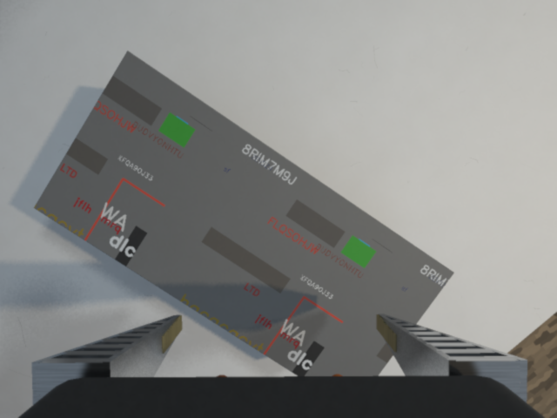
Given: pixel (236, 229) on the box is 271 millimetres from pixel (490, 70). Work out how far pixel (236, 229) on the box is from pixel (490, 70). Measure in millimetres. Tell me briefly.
It's 271 millimetres.
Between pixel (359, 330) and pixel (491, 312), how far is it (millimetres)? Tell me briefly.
176 millimetres
